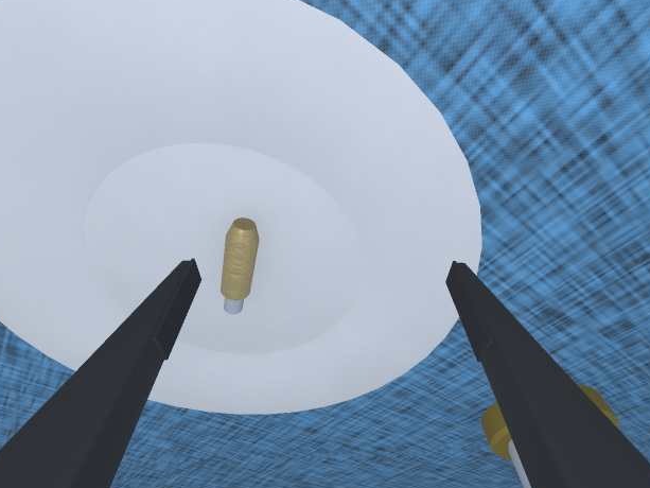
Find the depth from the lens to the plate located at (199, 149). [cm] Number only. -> 11.8
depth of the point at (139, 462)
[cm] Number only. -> 30.1
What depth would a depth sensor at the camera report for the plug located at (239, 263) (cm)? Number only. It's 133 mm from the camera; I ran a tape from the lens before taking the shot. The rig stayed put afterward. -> 13.3
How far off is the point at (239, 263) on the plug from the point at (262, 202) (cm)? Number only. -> 2.8
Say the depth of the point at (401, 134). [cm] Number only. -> 10.4
